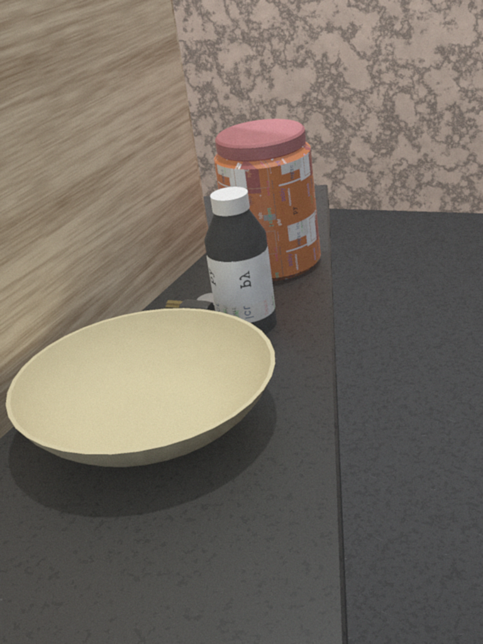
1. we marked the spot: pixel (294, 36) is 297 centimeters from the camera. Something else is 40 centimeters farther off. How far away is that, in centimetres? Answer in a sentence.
That comes to 337 centimeters.
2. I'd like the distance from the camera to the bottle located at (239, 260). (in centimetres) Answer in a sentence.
The camera is 69.7 centimeters from the bottle located at (239, 260).
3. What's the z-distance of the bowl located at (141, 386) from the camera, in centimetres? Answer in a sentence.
The camera is 67.6 centimeters from the bowl located at (141, 386).
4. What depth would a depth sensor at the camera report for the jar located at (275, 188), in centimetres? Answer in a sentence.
It's 77.3 centimeters away.
